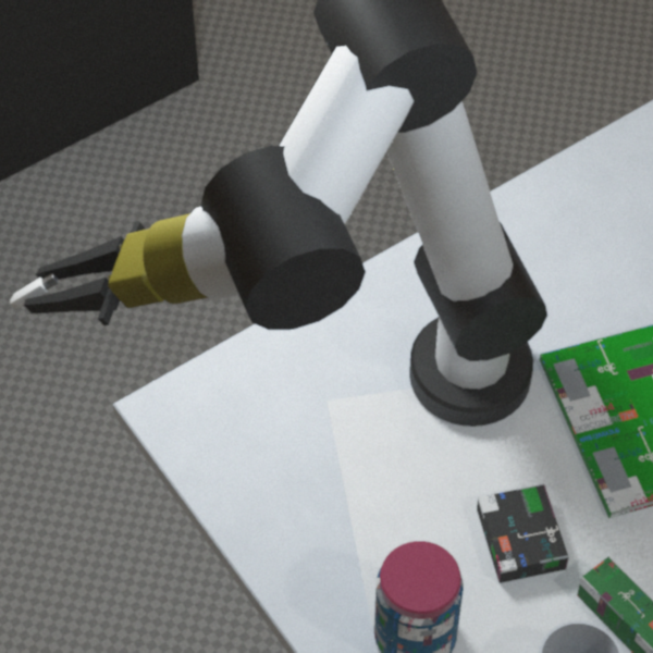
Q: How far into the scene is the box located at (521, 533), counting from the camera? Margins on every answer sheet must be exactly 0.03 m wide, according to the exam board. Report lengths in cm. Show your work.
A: Actual size ~ 7.5 cm
Edges: (487, 544), (556, 522)
Size in the image = sqrt((556 - 487)**2 + (544 - 522)**2) = 72 px
Focal length ~ 1870 px
Distance from the camera = focal length * actual size / size in the image = 1870 * 7.5 / 72 = 194.8 cm
